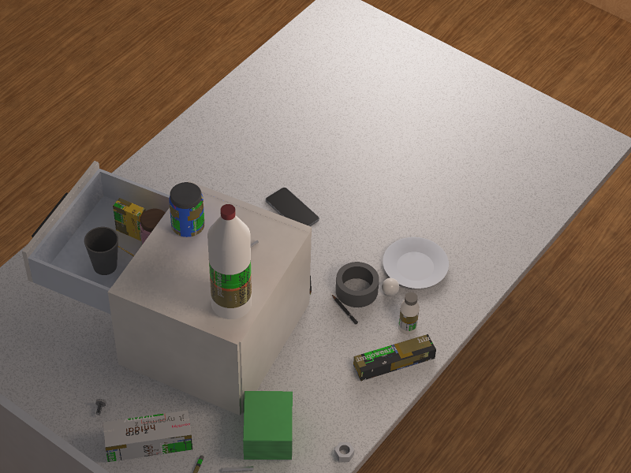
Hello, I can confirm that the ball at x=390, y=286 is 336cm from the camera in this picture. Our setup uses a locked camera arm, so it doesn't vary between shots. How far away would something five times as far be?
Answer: 1680cm
